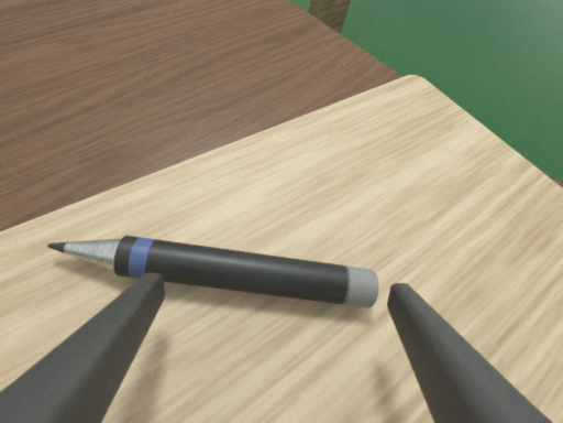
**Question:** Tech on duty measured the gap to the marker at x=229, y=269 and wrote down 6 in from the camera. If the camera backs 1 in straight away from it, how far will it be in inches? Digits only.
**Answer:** 7

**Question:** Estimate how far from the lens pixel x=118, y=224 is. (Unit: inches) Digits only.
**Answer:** 7

